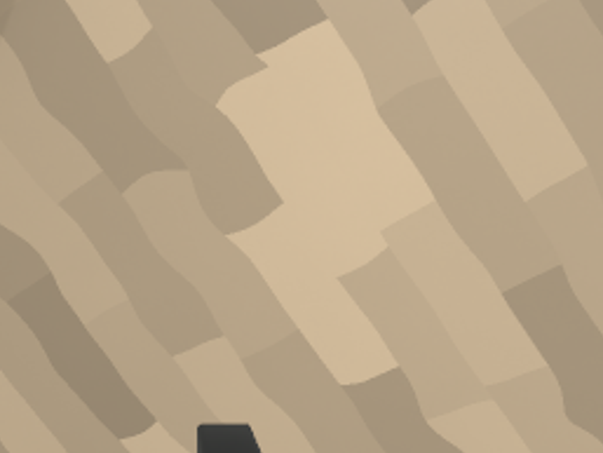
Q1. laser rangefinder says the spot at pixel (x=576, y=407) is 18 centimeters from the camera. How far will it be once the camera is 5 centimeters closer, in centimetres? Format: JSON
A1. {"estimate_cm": 13}

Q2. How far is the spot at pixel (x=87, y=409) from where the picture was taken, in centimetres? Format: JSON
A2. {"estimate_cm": 18}

